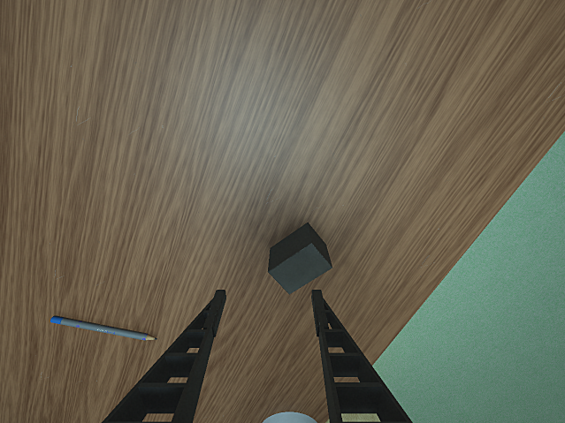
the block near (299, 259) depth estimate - 234 millimeters.
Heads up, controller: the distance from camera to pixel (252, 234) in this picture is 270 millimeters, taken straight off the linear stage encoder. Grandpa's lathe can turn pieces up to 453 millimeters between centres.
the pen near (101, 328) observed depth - 312 millimeters.
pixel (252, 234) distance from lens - 270 millimeters.
